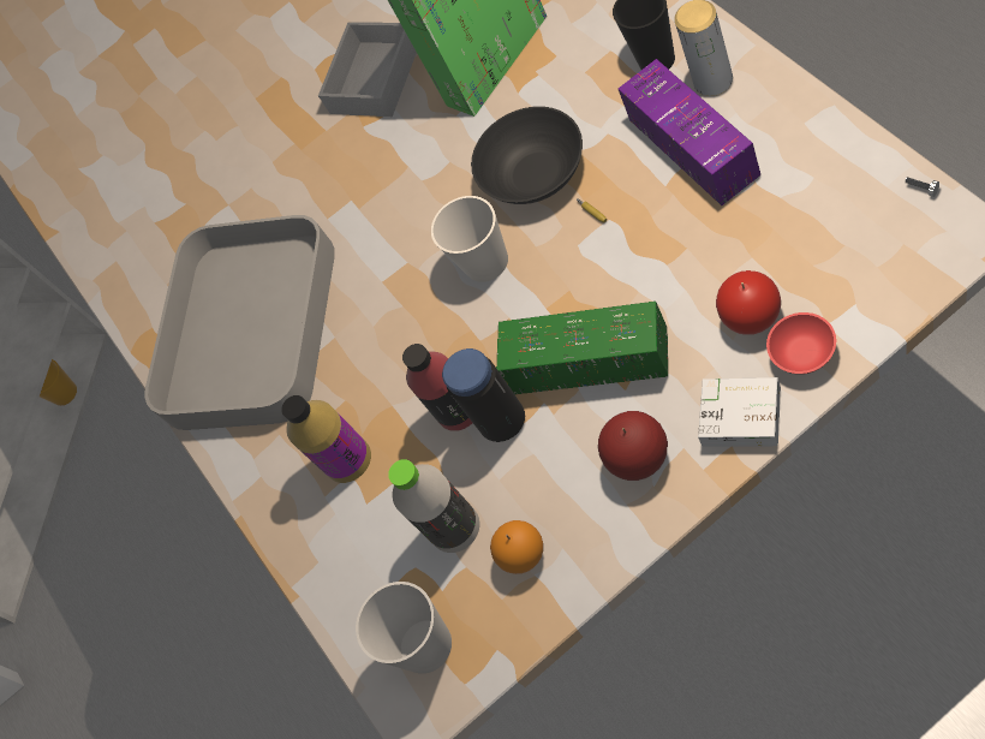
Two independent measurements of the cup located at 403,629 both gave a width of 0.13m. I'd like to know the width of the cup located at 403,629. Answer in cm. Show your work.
Actual size ≈ 13.0 cm, as given
Answer: 13.0 cm
